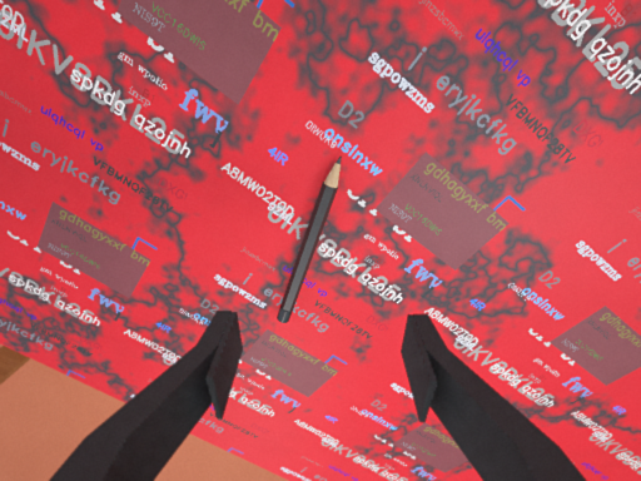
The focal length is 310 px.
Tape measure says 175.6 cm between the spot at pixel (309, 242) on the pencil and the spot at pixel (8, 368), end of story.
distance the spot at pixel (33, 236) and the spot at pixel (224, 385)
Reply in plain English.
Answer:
As the crow flies, the spot at pixel (33, 236) to the spot at pixel (224, 385) is 21.9 cm.
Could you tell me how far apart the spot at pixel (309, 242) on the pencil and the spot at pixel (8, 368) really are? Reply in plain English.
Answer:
Straight-line distance, the spot at pixel (309, 242) on the pencil to the spot at pixel (8, 368): 175.6 cm.
